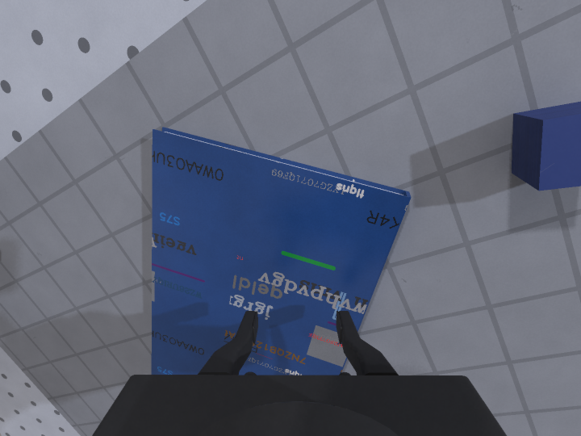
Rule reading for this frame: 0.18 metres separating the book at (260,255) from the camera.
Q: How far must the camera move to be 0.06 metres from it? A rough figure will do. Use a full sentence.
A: Going by the figure you gave, it's 0.12 metres.
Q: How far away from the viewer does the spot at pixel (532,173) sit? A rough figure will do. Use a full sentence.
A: The spot at pixel (532,173) is at a depth of 0.12 metres.
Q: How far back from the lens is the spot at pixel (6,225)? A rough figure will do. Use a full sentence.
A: The spot at pixel (6,225) is at a depth of 0.24 metres.
